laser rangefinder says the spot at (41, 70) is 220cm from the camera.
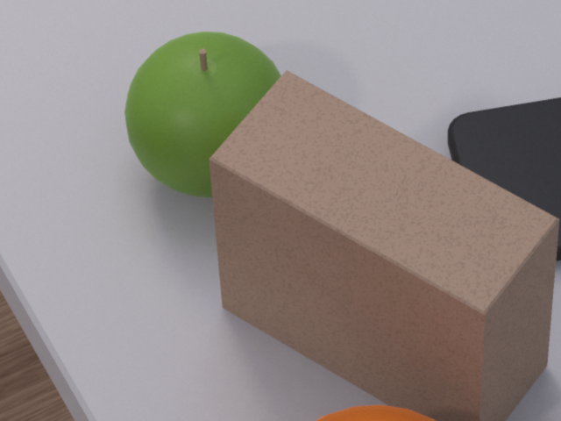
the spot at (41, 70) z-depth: 220cm
